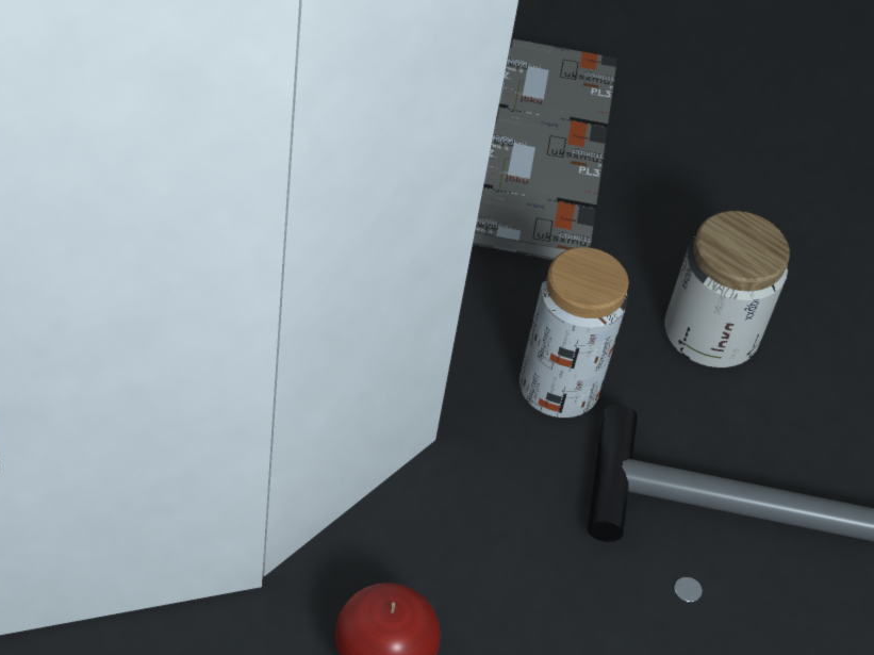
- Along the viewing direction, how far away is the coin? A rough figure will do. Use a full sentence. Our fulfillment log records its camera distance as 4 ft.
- Measured from the camera, the coin is 4 ft away.
